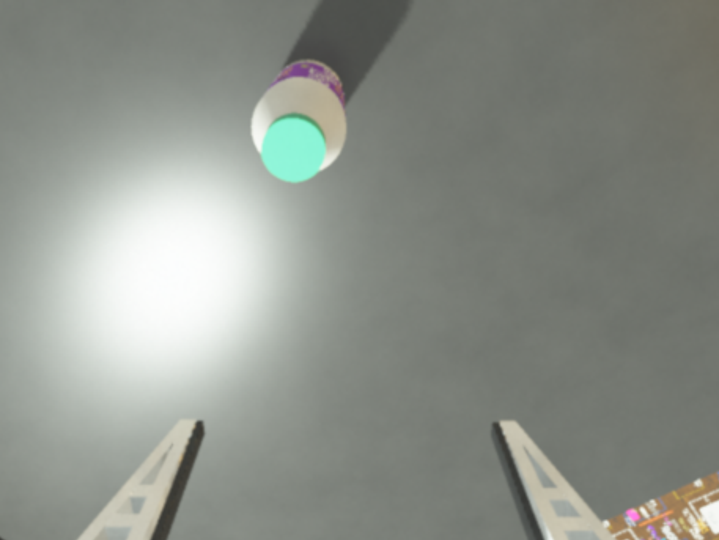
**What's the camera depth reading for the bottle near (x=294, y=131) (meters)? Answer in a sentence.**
The depth is 0.236 meters.

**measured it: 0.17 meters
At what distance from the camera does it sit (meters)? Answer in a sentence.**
That's given as 0.17 meters.

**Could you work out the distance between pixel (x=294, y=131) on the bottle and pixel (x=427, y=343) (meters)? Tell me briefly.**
Straight line: 0.203 meters.

